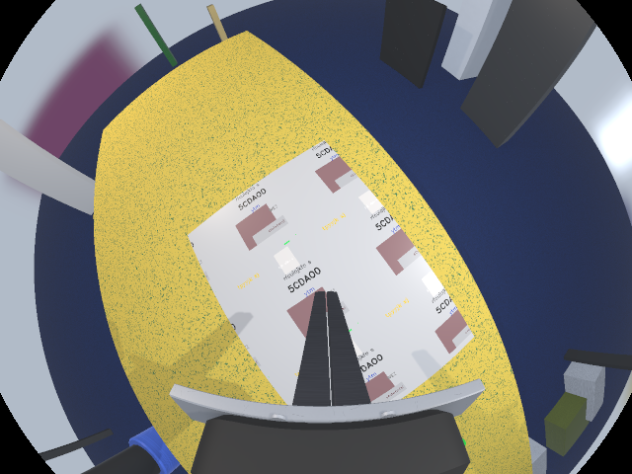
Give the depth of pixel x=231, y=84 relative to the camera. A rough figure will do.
around 0.31 meters
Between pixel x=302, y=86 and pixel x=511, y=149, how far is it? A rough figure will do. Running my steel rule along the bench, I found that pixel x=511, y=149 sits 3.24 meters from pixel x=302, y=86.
3.24 meters
